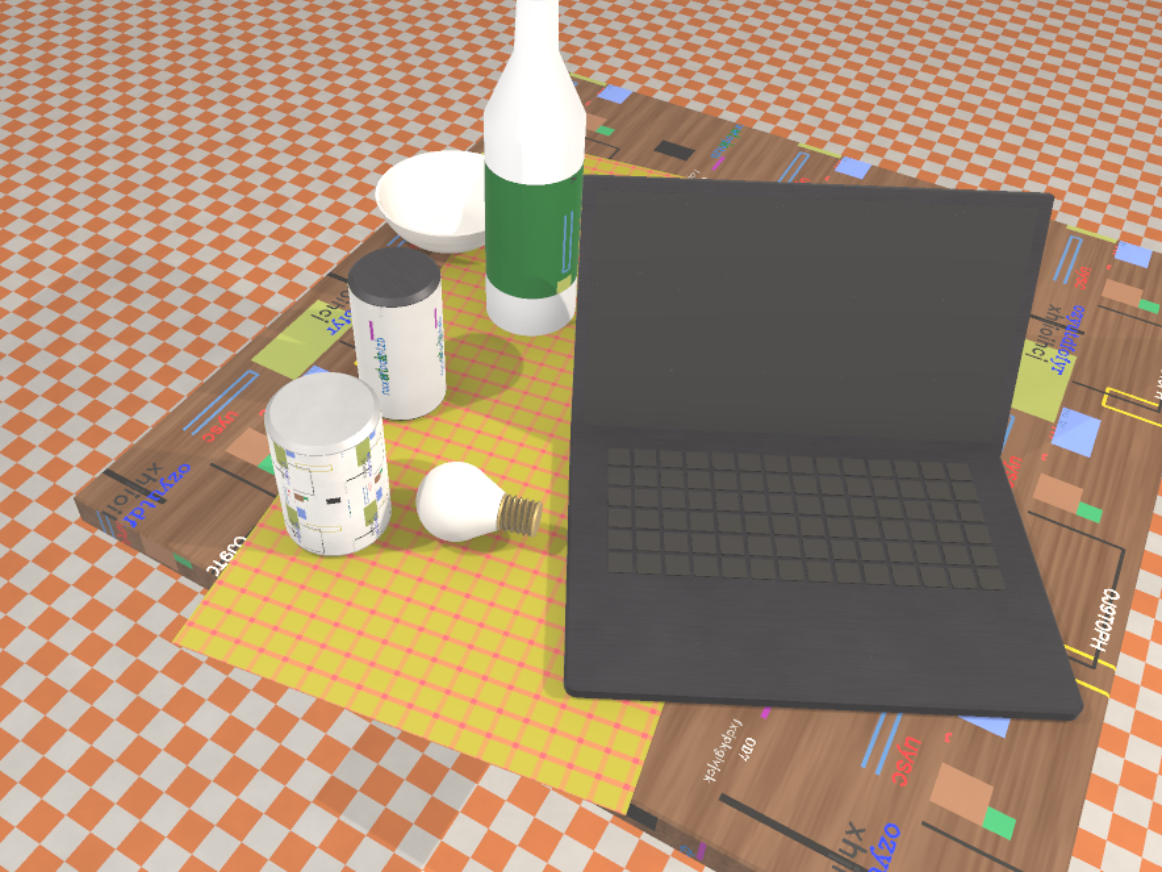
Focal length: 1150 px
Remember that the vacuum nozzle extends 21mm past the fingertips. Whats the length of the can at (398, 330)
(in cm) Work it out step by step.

Depth ≈ 84.8 cm
Edges: (390, 248), (409, 418)
Size in pixels = √((409 − 390)² + (418 − 248)²) = 171 px
Real size = depth × size in pixels / focal length = 84.8 × 171 / 1150 = 12.6 cm
